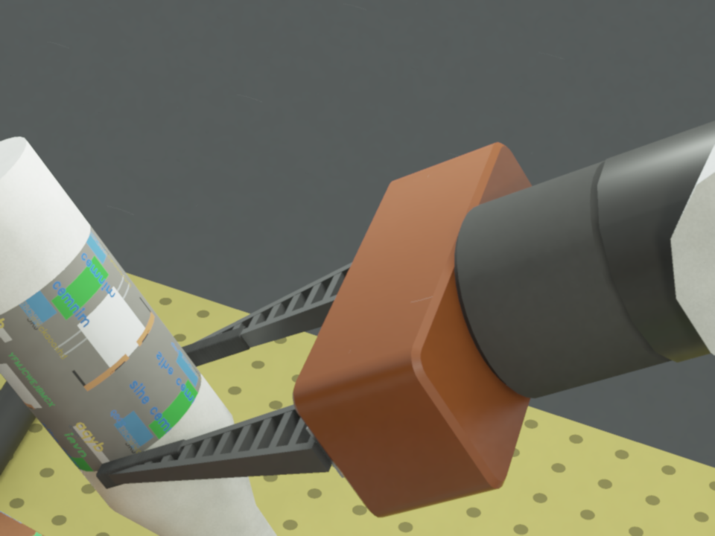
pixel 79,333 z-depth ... 60.3 cm
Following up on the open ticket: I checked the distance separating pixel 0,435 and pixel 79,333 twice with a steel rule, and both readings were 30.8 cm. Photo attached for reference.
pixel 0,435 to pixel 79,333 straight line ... 30.8 cm
